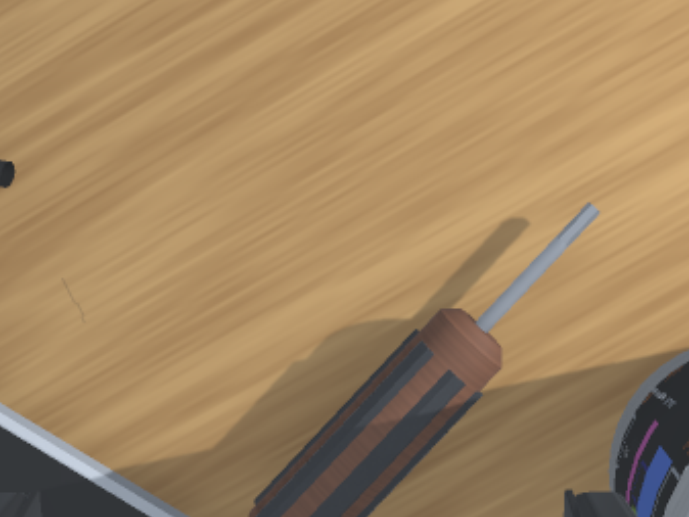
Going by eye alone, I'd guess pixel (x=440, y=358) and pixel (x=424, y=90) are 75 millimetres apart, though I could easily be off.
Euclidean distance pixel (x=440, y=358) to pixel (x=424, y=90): 62 millimetres
